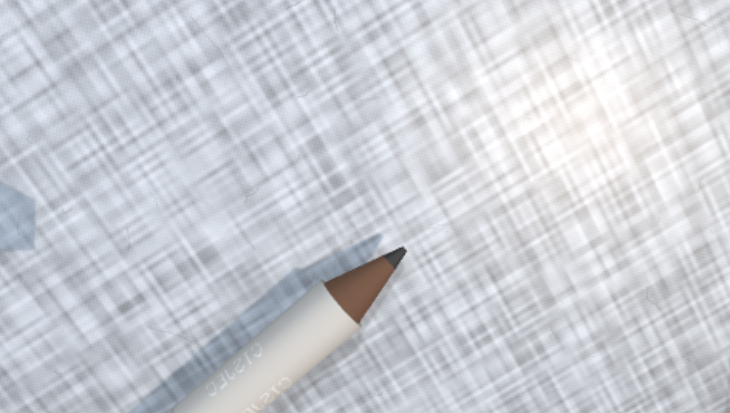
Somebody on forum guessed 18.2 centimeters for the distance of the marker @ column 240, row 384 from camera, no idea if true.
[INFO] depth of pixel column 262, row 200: 23.9 centimeters
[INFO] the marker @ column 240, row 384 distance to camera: 23.5 centimeters
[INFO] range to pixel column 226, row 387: 23.6 centimeters
